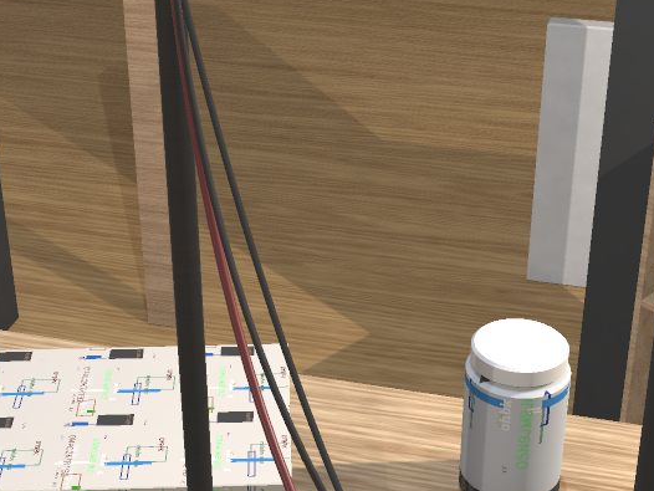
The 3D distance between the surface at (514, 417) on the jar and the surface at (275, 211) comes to 249.1 cm.
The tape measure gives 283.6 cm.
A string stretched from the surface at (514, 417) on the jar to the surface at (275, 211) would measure 283.6 cm.
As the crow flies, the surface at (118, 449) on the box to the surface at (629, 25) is 158.3 cm.
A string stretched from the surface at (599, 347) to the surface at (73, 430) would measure 178 cm.
